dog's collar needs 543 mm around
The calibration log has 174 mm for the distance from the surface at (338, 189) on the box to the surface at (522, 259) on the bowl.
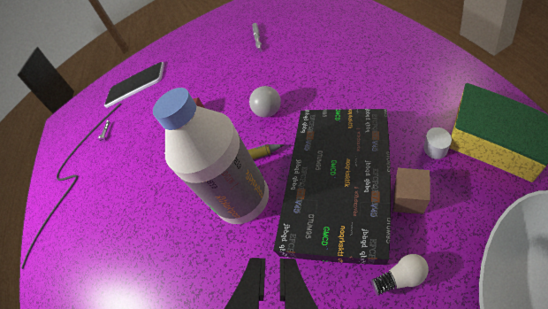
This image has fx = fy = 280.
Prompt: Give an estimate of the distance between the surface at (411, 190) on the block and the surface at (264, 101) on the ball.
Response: 171 mm

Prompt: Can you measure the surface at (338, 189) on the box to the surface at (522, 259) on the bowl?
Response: 174 mm

